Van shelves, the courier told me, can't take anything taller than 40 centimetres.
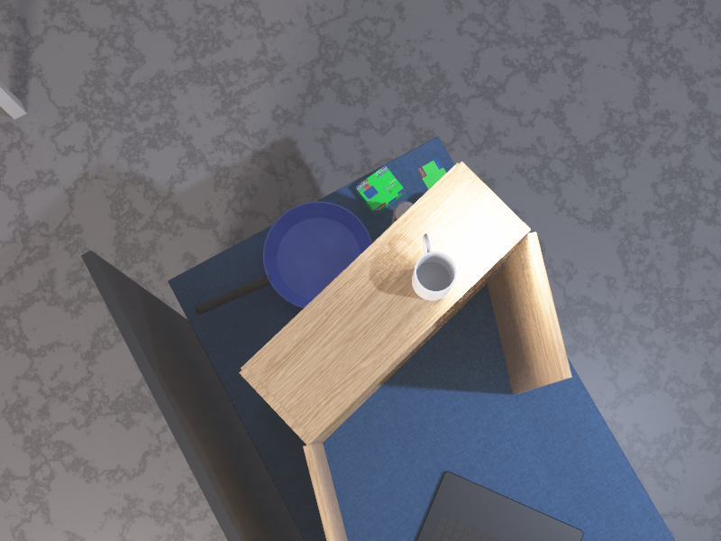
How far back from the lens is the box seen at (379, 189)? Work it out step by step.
Physical span: about 8.4 cm
Endpoints: (364, 201), (395, 178)
Span in the image = sqrt((395 - 364)^2 + (201 - 178)^2) = 39 px
Focal length: about 1010 px
Distance from the camera = focal length * physical span / span in the image = 1010 * 8.4 / 39 = 217.5 cm
